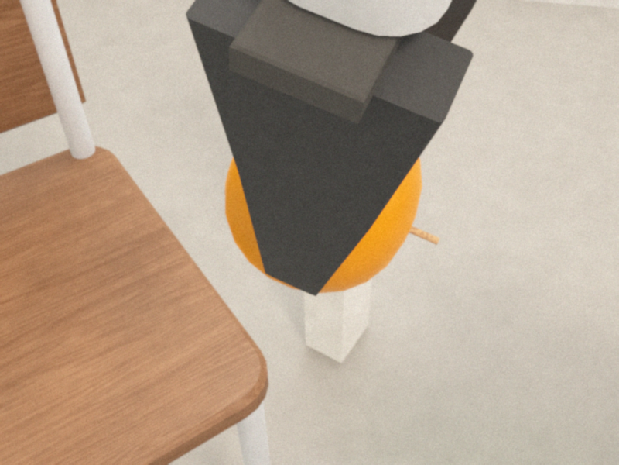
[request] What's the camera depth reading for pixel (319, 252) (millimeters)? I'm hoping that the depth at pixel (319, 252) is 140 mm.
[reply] Depth: 183 mm.
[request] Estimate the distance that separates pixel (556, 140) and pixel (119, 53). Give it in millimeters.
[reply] Roughly 1110 mm in a straight line.
